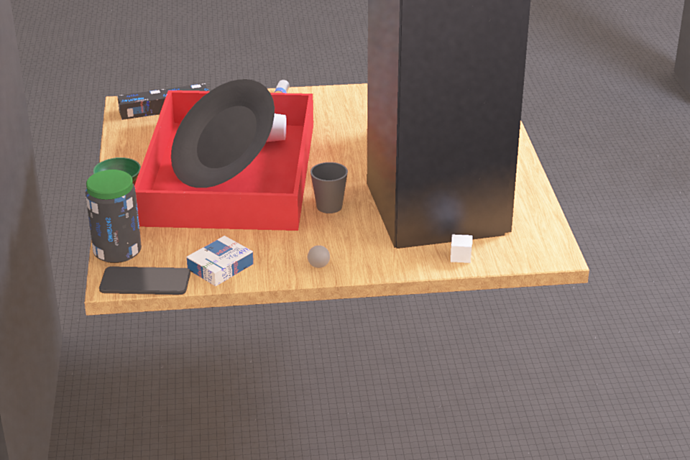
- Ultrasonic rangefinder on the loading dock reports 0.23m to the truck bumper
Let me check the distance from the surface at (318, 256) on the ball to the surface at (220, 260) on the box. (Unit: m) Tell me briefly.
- About 0.17m.
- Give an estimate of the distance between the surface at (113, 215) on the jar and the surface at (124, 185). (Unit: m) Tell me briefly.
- approx 0.06m
